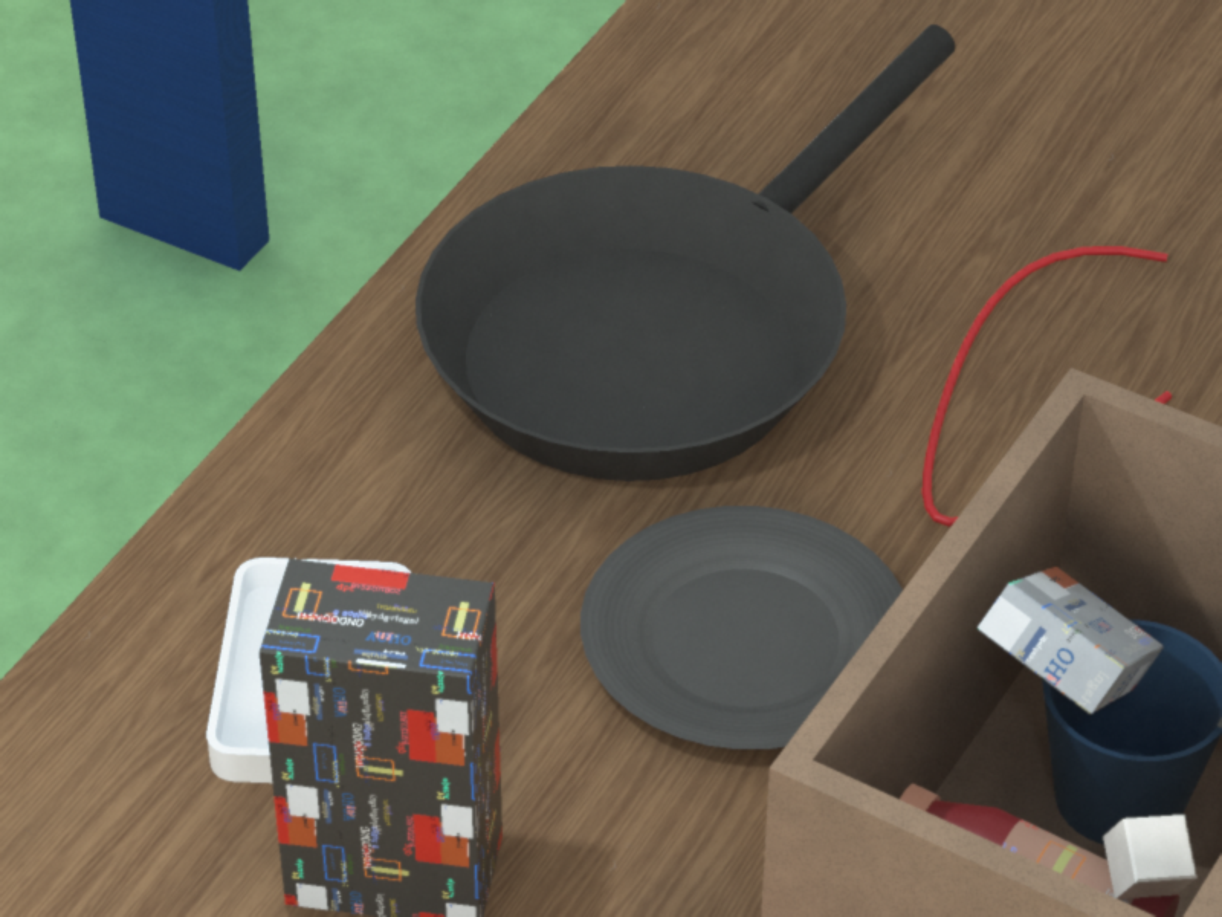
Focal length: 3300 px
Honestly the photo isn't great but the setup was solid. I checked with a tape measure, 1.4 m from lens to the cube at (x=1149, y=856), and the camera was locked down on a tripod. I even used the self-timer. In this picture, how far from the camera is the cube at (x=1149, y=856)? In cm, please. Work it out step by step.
Distance from the camera ≈ 140.0 cm (given)
So the depth is 140.0 cm.
